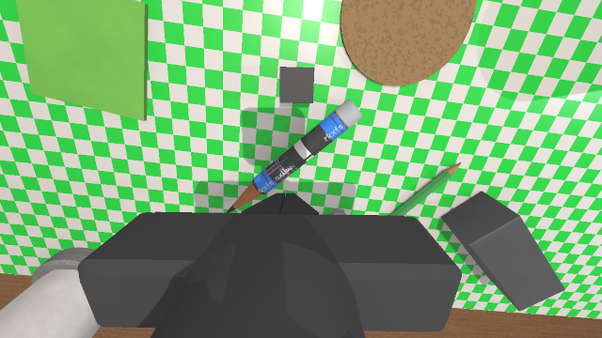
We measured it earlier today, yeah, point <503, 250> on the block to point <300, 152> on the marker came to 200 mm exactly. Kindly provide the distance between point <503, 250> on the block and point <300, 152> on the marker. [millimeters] 200 mm
